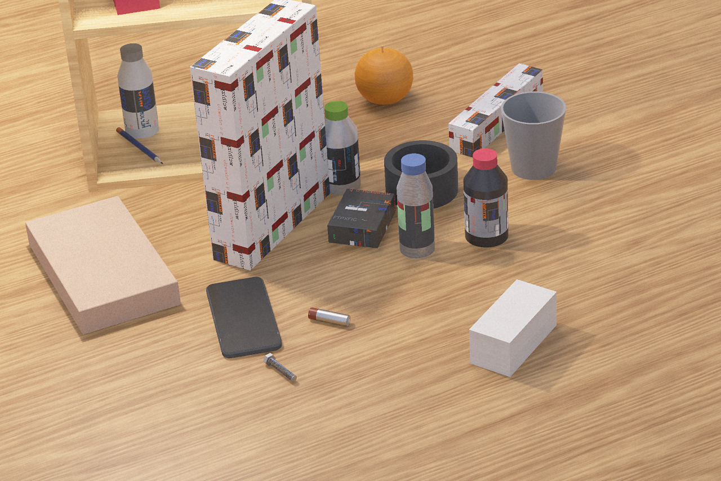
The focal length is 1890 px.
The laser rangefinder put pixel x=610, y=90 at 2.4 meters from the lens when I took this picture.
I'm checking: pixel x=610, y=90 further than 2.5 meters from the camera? no
